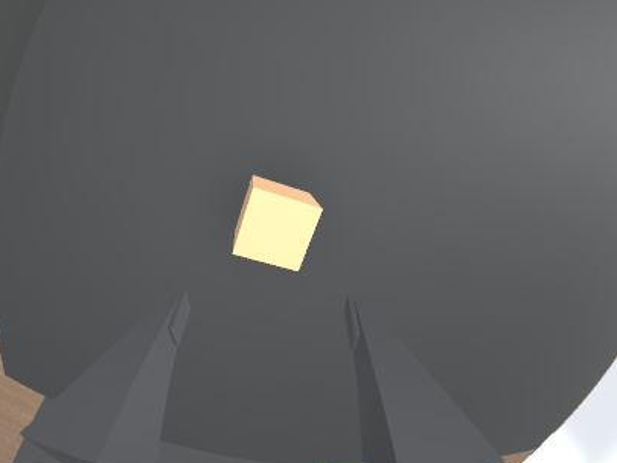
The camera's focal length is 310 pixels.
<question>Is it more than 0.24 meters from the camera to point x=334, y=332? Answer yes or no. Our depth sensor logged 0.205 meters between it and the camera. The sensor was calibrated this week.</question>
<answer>no</answer>
